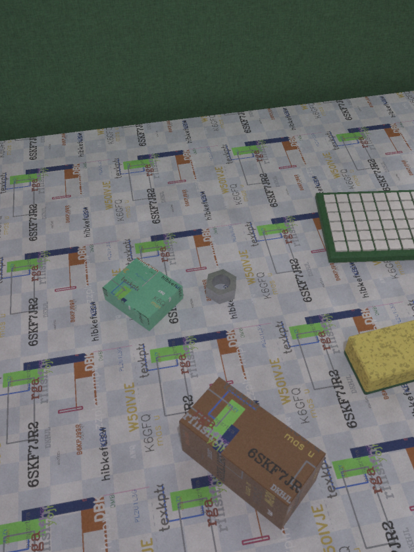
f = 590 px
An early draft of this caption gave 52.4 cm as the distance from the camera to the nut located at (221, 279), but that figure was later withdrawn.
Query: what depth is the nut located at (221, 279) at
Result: 80.7 cm.
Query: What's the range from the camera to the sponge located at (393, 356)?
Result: 69.8 cm.
